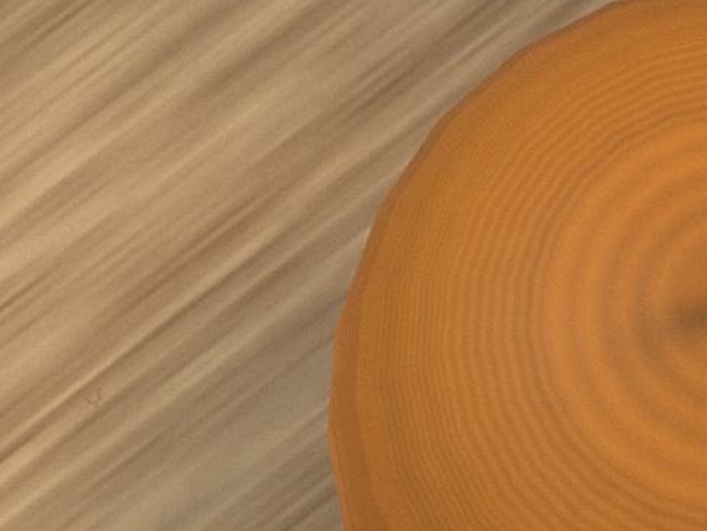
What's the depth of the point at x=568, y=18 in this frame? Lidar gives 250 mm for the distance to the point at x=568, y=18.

250 mm

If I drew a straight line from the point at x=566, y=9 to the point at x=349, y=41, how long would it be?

19 mm

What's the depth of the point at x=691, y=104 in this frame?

189 mm

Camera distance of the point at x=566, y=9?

250 mm

